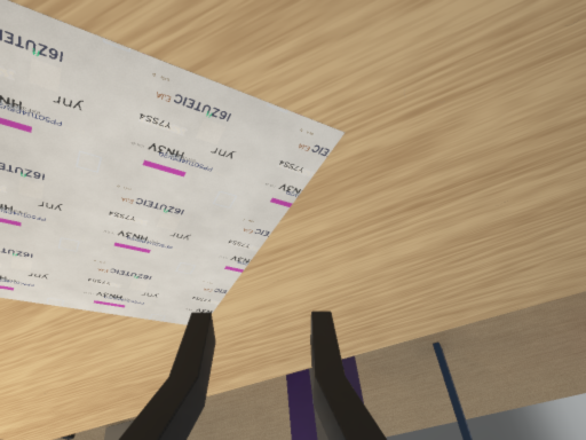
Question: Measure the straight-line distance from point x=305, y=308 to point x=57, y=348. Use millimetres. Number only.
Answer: 287

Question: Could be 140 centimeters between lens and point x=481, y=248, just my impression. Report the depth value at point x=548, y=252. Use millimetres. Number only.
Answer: 442

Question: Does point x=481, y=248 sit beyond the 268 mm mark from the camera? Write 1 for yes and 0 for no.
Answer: 1

